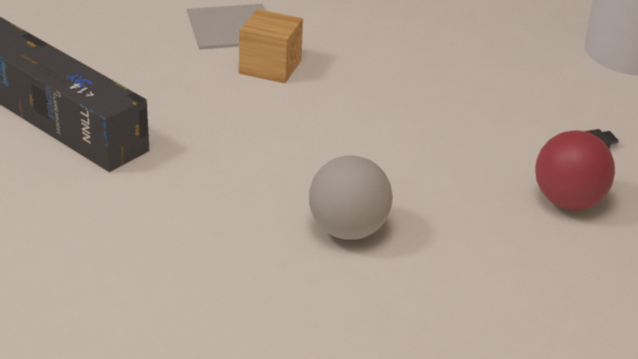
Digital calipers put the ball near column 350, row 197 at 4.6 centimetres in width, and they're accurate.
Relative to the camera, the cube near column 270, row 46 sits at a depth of 80.3 centimetres.
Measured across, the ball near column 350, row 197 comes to 4.6 centimetres.
